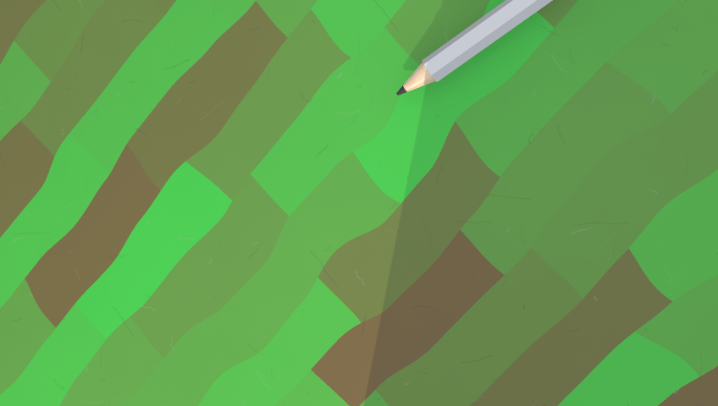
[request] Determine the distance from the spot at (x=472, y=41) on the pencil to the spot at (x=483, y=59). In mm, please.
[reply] 12
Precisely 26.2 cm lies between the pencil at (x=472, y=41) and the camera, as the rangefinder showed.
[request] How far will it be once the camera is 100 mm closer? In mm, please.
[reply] 162
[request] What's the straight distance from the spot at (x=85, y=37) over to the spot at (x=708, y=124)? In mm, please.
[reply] 258
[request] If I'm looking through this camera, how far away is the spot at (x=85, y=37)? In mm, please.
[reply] 312
